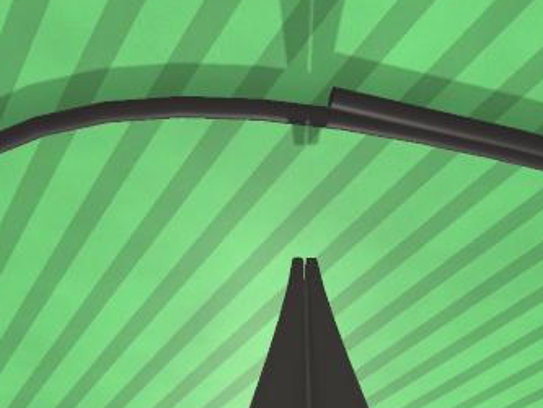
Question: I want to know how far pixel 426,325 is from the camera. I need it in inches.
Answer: 7.4 inches

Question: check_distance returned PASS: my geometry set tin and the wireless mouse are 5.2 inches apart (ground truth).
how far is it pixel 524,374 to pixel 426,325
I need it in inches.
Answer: 2.4 inches

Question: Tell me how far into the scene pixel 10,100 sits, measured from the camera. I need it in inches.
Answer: 5 inches

